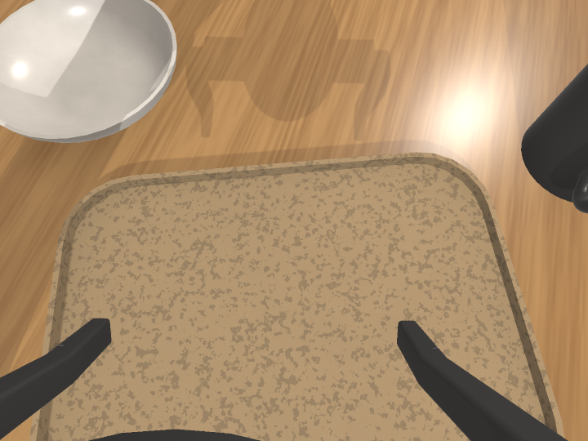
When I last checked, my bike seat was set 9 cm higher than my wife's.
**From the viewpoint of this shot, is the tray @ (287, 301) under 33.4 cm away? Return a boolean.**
True

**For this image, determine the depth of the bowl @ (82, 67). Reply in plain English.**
Somewhere near 33.2 cm.

